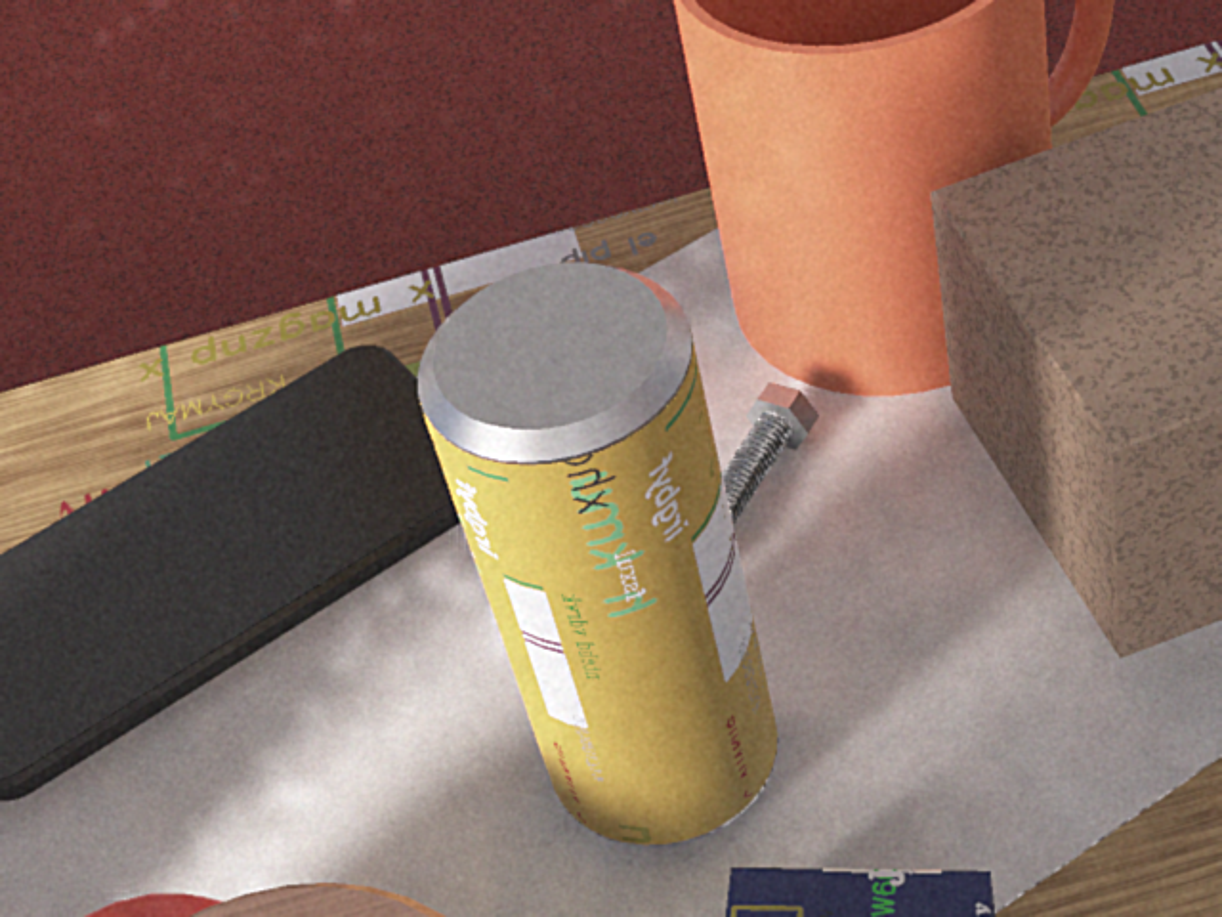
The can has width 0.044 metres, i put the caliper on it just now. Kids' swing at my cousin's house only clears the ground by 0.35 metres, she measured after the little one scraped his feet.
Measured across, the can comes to 0.044 metres.
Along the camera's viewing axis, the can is 0.369 metres out.
